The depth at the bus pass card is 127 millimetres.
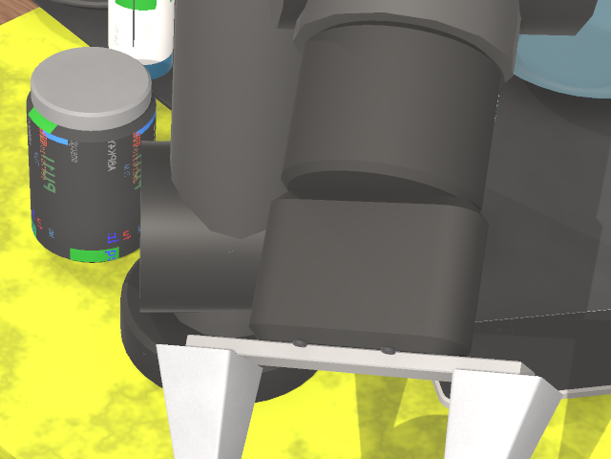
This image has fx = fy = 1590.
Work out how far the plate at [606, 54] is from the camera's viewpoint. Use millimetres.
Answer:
1363 millimetres
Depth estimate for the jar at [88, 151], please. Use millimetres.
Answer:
1048 millimetres
